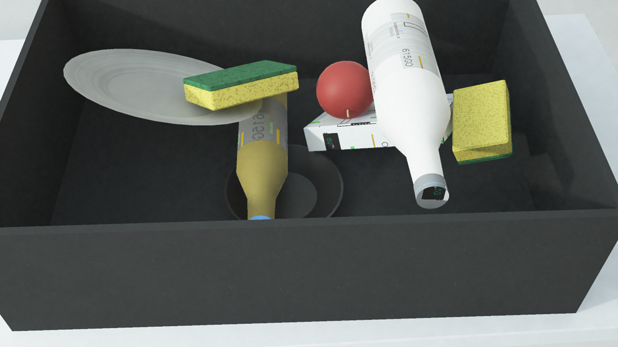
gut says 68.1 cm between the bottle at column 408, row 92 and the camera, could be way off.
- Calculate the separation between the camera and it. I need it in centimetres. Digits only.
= 66.5
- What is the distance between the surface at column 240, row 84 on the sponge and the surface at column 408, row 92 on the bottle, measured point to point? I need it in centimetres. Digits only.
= 18.7
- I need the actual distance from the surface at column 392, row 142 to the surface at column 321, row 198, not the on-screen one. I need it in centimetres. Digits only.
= 15.8
